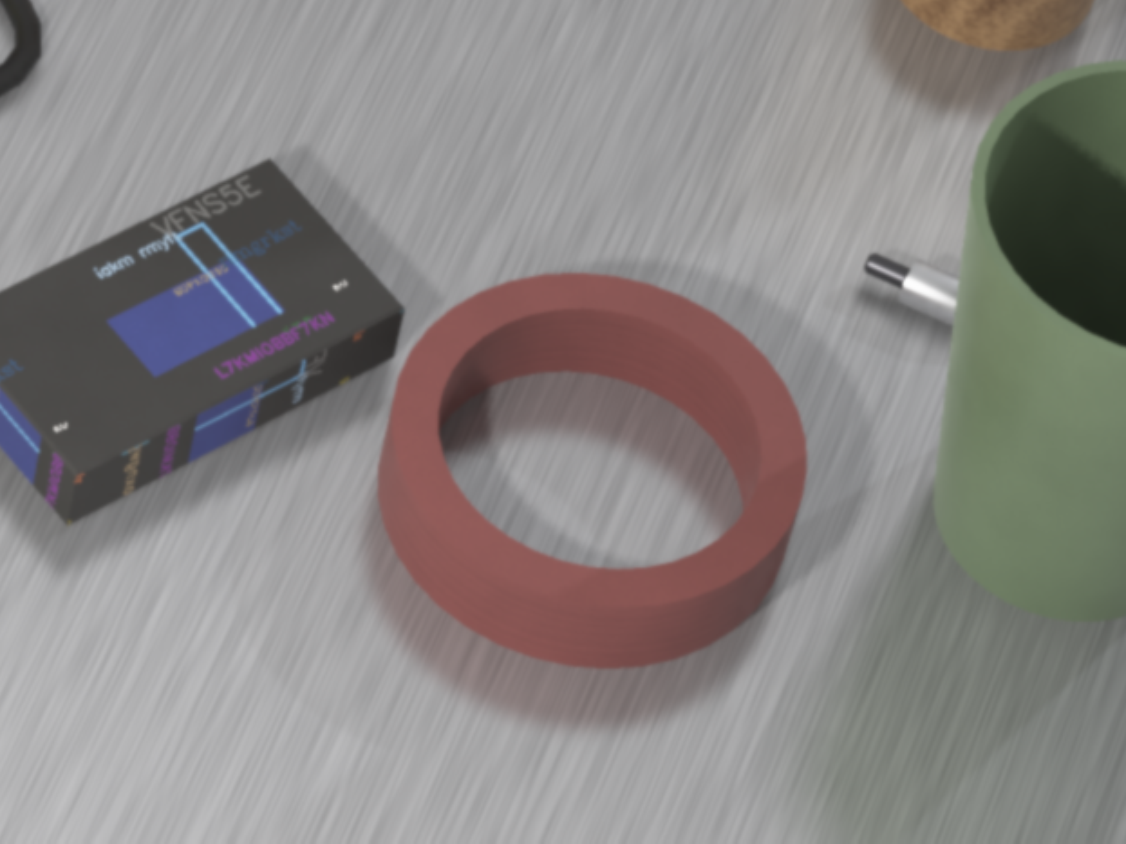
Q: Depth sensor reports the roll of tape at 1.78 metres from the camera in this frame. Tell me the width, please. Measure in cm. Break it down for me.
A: Distance ~ 178.0 cm (as stated)
Opposite edges: (387, 422), (793, 518)
Size in pixels = sqrt((793 - 387)**2 + (518 - 422)**2) = 417 px
Focal length ~ 7740 px
True size = distance * size in pixels / focal length = 178.0 * 417 / 7740 = 9.6 cm
